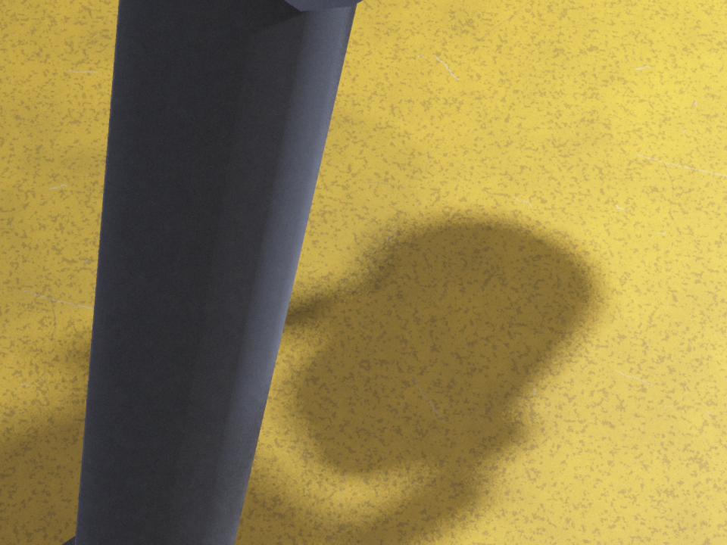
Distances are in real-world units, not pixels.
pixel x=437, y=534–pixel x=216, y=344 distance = 40.6 centimetres
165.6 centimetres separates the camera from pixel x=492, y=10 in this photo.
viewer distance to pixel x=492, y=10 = 165.6 centimetres
